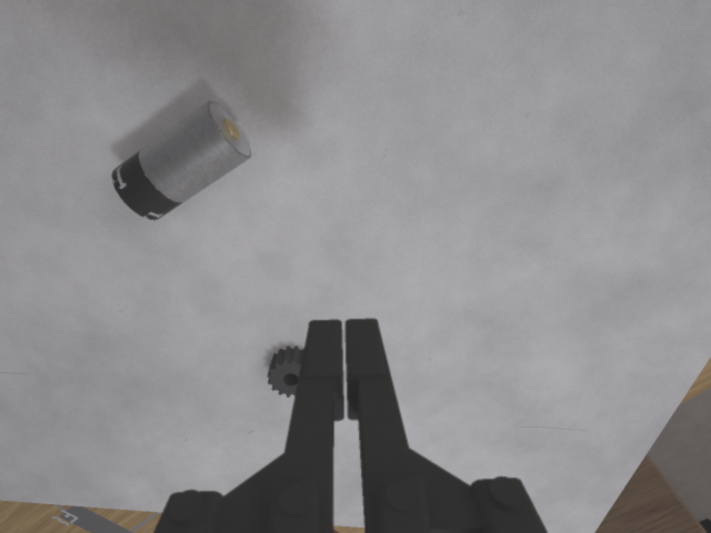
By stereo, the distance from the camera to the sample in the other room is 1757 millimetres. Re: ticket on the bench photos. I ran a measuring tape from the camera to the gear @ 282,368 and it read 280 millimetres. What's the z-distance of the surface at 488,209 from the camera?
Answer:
The depth is 251 millimetres.
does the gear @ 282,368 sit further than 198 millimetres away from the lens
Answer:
yes
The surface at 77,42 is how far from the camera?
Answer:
208 millimetres.
